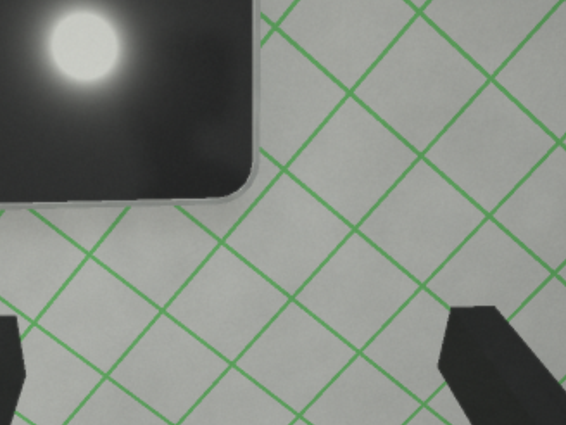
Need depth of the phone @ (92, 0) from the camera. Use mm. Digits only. 133
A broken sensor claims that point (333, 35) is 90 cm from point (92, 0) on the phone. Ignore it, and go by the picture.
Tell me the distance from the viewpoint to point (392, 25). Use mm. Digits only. 155
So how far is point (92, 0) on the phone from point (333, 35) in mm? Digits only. 59
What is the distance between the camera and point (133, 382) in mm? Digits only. 162
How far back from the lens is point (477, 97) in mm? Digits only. 162
